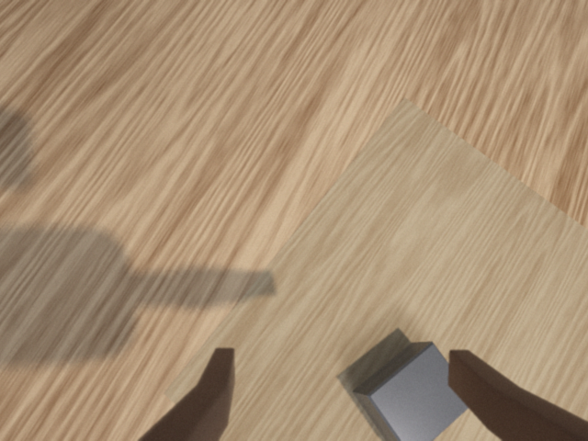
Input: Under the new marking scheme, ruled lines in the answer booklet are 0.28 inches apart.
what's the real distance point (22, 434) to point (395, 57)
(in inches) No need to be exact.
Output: About 13 inches
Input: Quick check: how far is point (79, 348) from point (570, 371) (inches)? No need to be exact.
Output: About 12 inches
